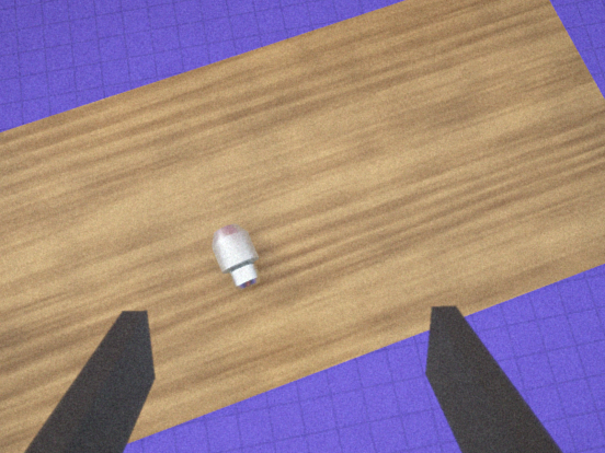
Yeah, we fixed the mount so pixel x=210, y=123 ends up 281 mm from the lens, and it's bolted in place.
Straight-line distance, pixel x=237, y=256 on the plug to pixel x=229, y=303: 33 mm.
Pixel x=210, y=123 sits 281 mm from the camera.
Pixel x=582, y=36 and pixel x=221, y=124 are 242 mm apart.
